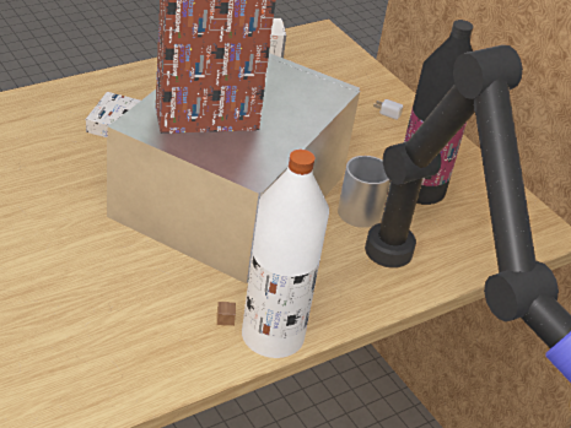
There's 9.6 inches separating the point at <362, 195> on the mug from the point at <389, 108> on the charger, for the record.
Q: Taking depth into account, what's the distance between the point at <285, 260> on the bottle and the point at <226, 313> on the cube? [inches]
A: 5.3 inches
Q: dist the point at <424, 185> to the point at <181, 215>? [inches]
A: 12.4 inches
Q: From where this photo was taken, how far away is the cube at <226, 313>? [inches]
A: 40.9 inches
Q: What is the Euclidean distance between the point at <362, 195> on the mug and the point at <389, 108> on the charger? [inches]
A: 9.6 inches
